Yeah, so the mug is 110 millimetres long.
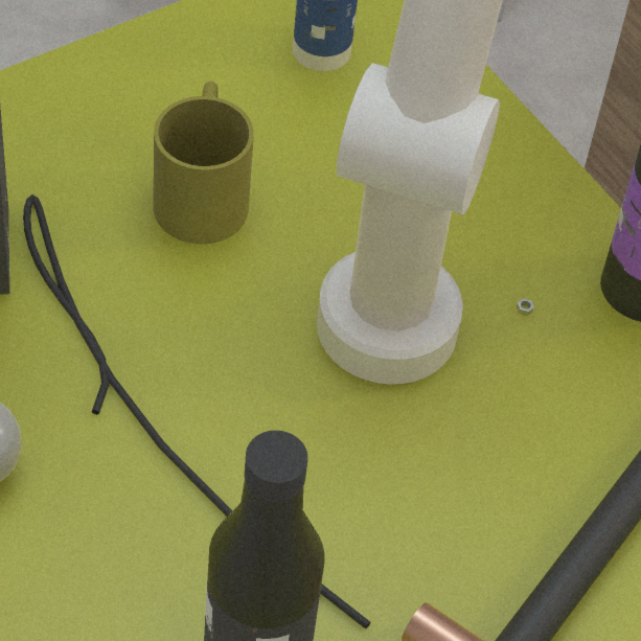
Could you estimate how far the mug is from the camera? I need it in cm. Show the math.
Physical size = 11.0 cm, as given
Edge pixels: (202, 243), (204, 85)
Size in pixels = sqrt((204 - 202)**2 + (243 - 85)**2) = 158 px
Focal length ~ 1920 px
Depth = focal length * physical size / size in pixels = 1920 * 11.0 / 158 = 133.7 cm
